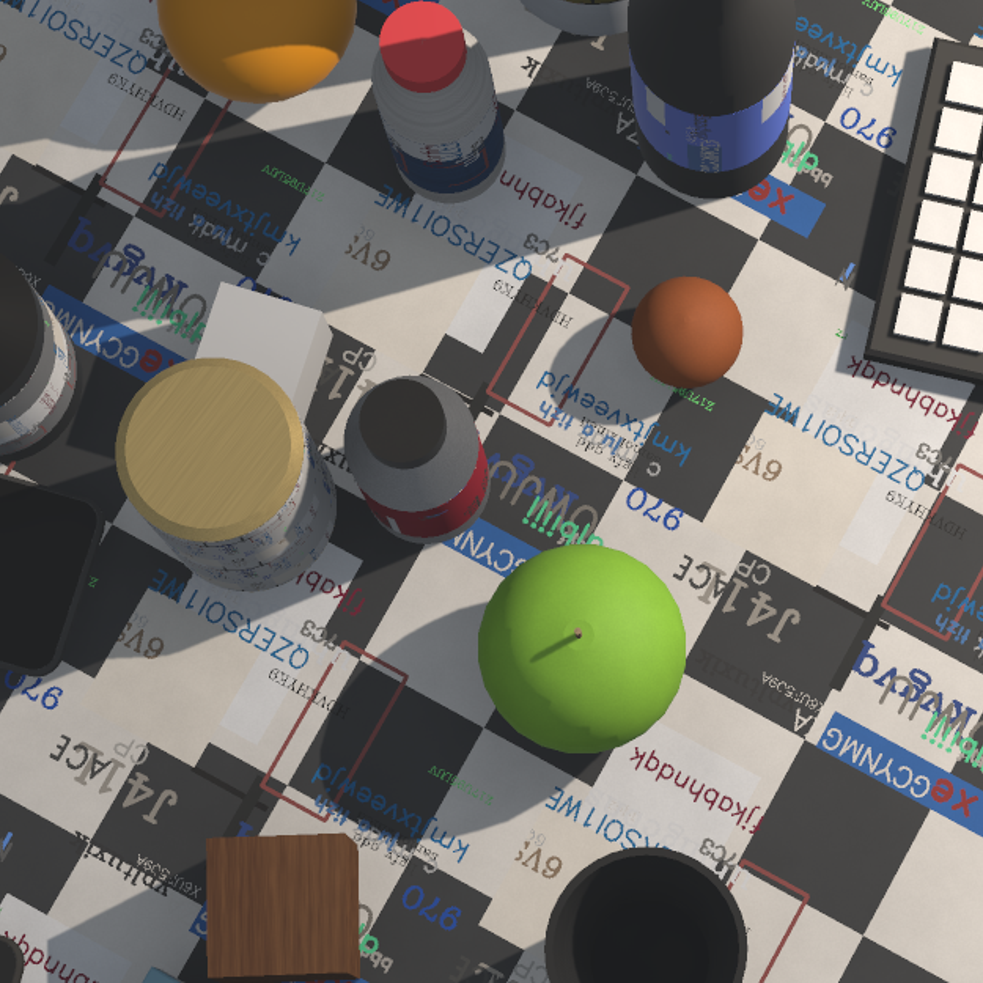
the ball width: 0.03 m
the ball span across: 0.03 m.
